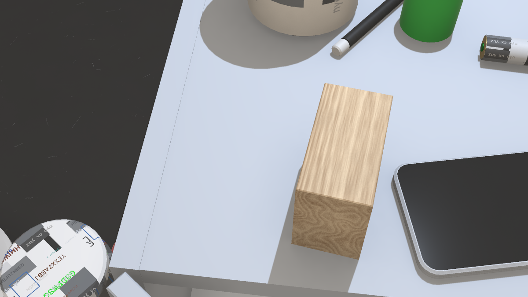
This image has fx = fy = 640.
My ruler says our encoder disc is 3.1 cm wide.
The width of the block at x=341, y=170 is 3.9 cm.
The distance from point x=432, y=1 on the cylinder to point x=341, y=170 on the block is 17.4 cm.
